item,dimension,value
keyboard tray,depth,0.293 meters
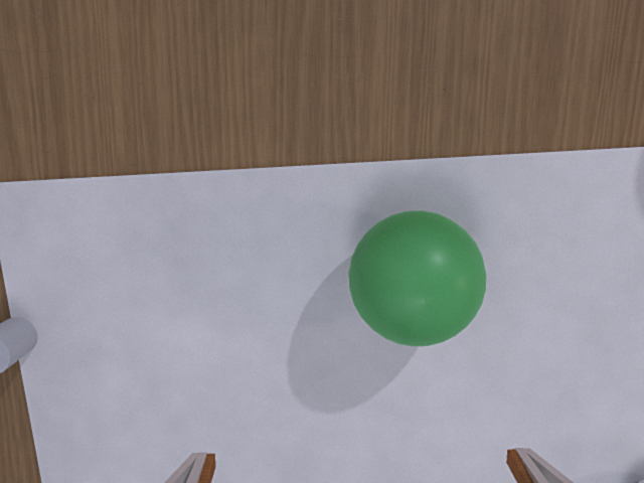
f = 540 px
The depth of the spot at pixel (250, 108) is 0.285 meters.
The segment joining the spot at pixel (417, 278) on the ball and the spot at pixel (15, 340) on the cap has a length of 0.217 meters.
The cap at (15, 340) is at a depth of 0.291 meters.
